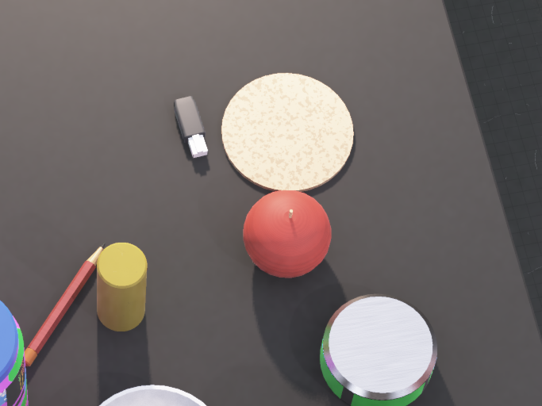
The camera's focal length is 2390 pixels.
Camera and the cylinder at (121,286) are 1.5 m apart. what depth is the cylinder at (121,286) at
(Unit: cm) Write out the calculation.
Depth = 150.0 cm (as stated)
Answer: 150.0 cm
